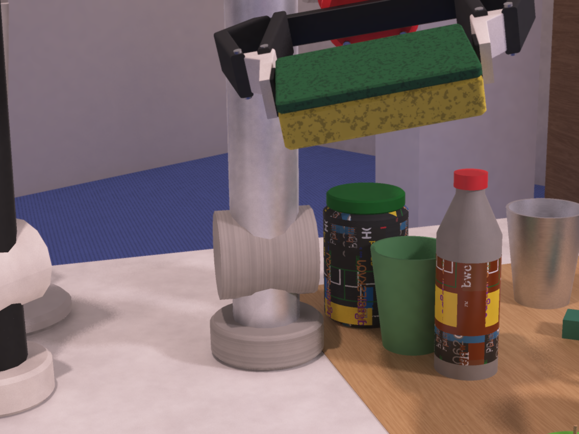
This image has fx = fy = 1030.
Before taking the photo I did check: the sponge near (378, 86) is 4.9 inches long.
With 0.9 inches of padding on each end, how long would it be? That comes to 6.7 inches.
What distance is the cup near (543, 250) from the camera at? The depth is 54.7 inches.
